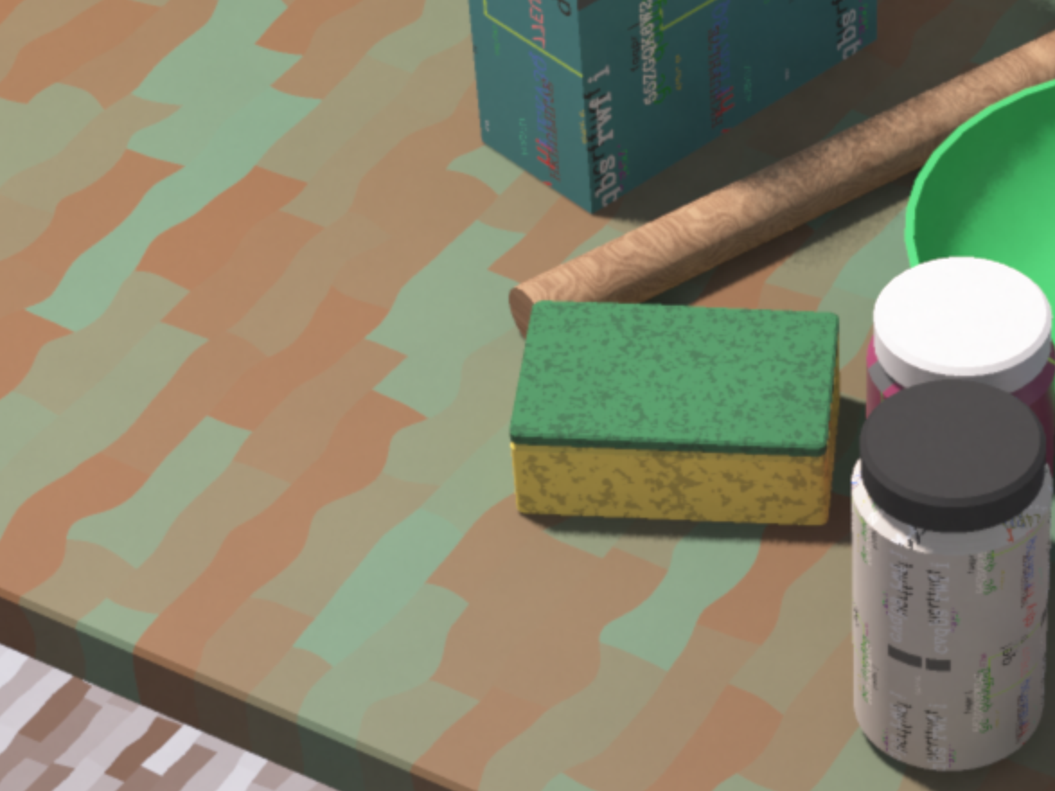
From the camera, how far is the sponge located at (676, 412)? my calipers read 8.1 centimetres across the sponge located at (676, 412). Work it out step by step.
True size = 8.1 cm (your figure)
Endpoints: (669, 519), (678, 307)
Size in pixels = sqrt((678 - 669)^2 + (519 - 307)^2) = 212 px
Focal length: about 3810 px
Distance = focal length * true size / size in pixels = 3810 * 8.1 / 212 = 145.6 cm
